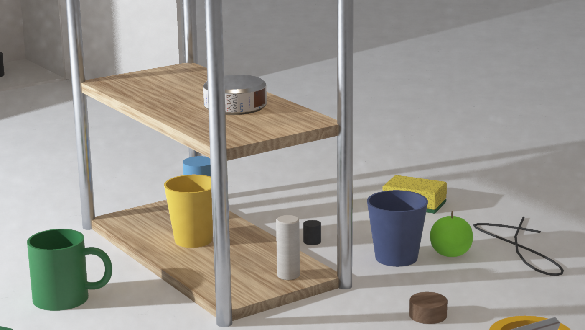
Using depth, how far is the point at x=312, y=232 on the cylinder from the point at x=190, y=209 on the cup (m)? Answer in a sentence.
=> In the real scene, the point at x=312, y=232 on the cylinder and the point at x=190, y=209 on the cup are separated by 0.2 meters, point to point.
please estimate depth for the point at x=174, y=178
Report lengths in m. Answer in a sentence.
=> The point at x=174, y=178 has a depth from the camera of 1.7 meters.
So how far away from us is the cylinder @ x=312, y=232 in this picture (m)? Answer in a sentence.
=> The cylinder @ x=312, y=232 is at a depth of 1.8 meters.
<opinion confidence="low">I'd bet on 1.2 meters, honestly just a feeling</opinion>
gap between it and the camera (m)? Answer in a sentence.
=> The depth of the cylinder @ x=312, y=232 is 1.8 meters.
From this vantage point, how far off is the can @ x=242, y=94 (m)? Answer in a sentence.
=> Relative to the camera, the can @ x=242, y=94 sits at a depth of 1.6 meters.
